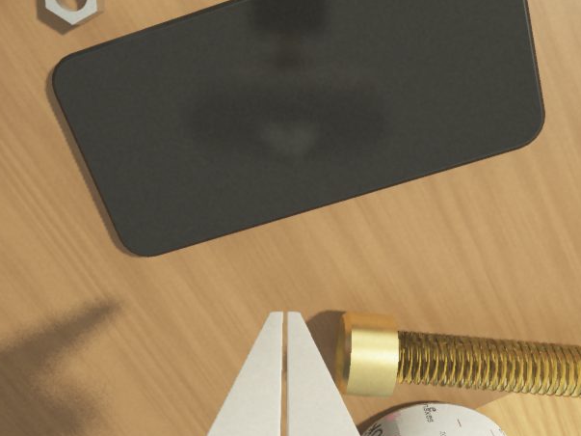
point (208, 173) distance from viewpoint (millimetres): 197
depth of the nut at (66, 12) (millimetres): 179
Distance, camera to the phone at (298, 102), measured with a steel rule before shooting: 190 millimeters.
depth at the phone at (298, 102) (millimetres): 190
